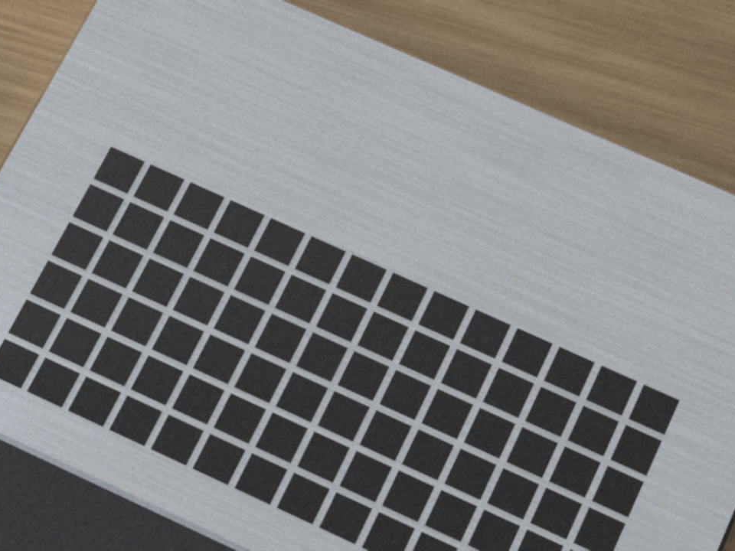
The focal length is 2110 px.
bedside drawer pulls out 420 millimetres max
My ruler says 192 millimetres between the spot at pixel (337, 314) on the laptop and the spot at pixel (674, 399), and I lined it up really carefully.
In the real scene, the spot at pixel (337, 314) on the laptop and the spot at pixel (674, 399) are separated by 192 millimetres, point to point.
